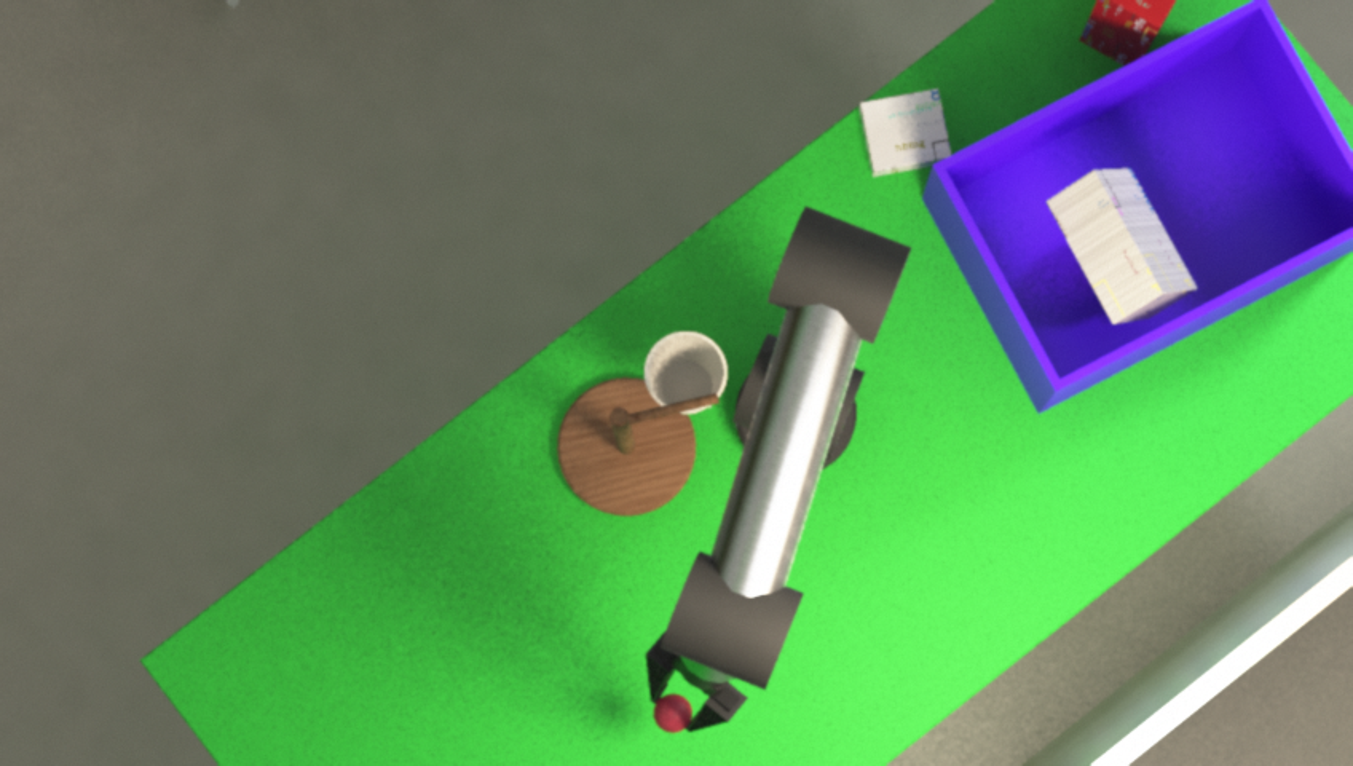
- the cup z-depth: 3.14 metres
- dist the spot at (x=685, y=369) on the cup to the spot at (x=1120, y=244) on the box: 0.46 metres
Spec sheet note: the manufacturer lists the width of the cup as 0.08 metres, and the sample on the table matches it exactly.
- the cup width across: 0.08 metres
